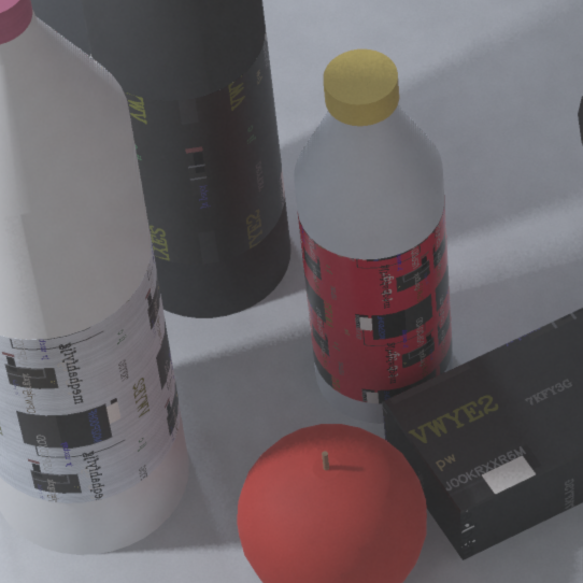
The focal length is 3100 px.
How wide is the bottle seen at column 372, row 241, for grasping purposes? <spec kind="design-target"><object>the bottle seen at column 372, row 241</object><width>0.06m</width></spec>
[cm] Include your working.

Distance ≈ 129.9 cm
Edge pixels: (301, 243), (446, 228)
Size in pixels = sqrt((446 - 301)^2 + (243 - 228)^2) = 146 px
Physical size = distance * size in pixels / focal length = 129.9 * 146 / 3100 = 6.1 cm
